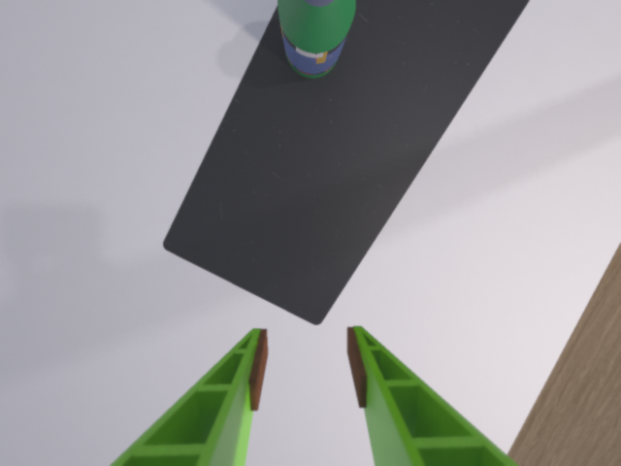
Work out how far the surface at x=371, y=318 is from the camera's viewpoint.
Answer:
~43.1 centimetres
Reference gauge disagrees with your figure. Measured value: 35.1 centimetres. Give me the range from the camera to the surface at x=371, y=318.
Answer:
35.1 centimetres
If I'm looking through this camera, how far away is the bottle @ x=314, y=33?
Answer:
~19.1 centimetres
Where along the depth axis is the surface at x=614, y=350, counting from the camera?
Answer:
~124.8 centimetres
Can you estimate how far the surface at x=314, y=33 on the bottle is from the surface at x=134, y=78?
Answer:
~18.6 centimetres
